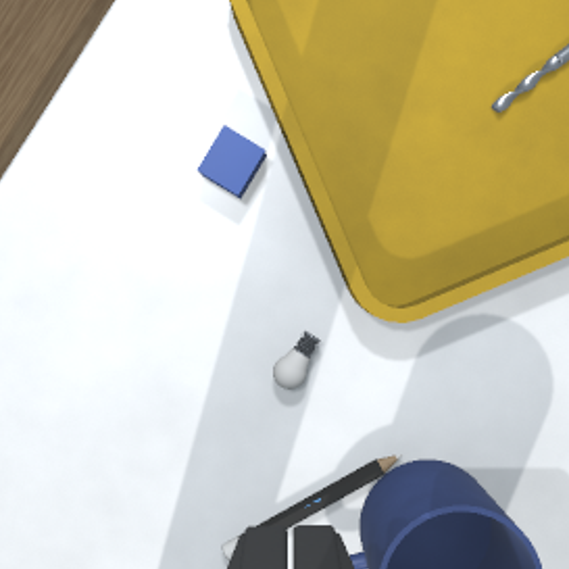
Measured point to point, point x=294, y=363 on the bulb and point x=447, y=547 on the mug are 142 millimetres apart.
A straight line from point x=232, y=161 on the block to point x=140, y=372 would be 134 millimetres long.
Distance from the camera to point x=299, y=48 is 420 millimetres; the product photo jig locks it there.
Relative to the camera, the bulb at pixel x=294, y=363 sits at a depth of 410 millimetres.
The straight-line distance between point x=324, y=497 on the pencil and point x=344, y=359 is 81 millimetres.
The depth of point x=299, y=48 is 420 millimetres.
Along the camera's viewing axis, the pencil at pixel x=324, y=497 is 419 millimetres out.
